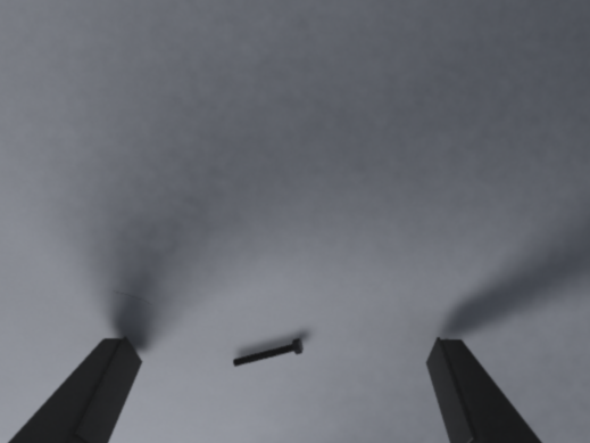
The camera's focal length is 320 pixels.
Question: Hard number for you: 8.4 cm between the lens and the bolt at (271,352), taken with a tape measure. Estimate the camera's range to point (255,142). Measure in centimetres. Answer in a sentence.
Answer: The depth is 5.5 cm.

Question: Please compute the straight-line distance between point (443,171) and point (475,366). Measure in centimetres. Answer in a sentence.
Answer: I get 4.6 cm.

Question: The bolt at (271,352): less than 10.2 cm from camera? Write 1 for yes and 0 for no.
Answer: 1

